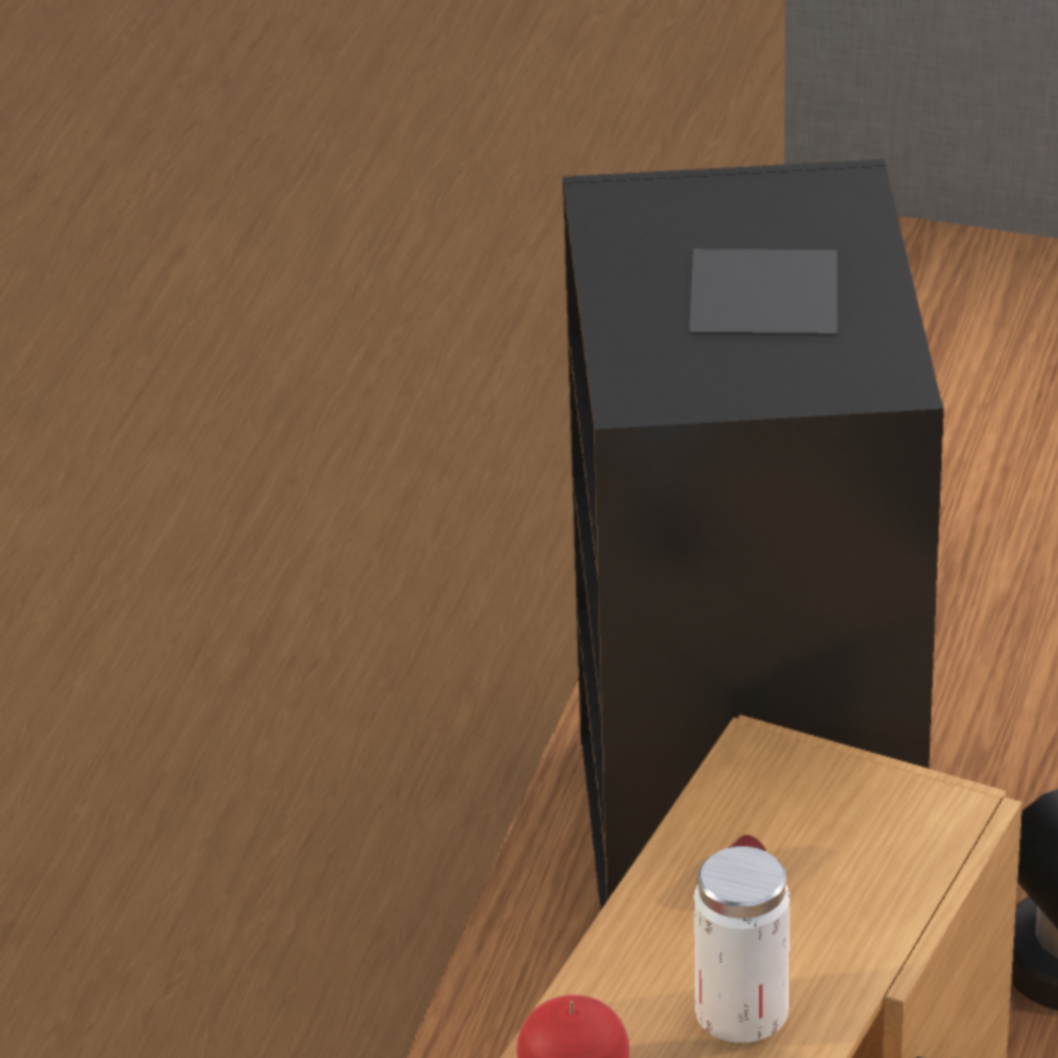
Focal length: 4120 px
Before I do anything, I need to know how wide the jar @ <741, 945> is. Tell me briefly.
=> About 0.06 m.
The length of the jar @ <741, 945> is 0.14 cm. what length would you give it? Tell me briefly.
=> That 0.14 cm doesn't fit this picture. I'd estimate 0.14 m.
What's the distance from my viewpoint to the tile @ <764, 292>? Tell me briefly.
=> Roughly 3.03 m from the viewpoint.
